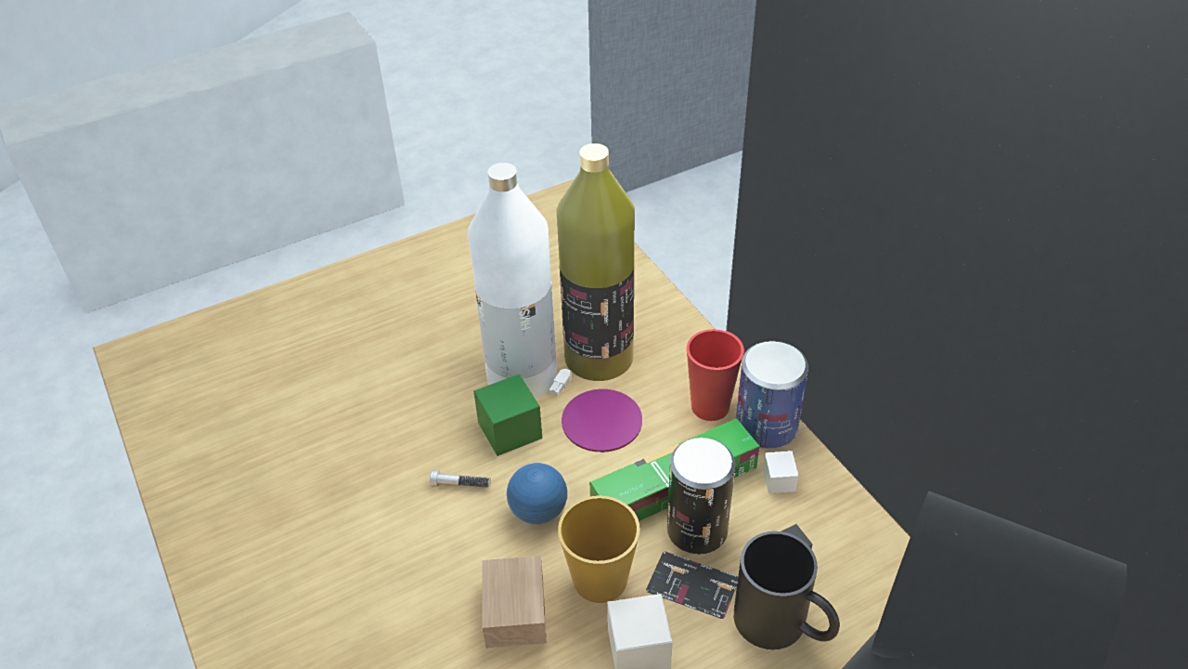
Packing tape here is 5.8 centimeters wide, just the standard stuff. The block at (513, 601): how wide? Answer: About 6 centimeters.
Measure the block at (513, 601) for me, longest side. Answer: About 8.6 centimeters.
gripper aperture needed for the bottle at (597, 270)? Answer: About 8.6 centimeters.
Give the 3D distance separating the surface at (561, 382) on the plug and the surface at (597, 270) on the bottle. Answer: About 17.6 centimeters.
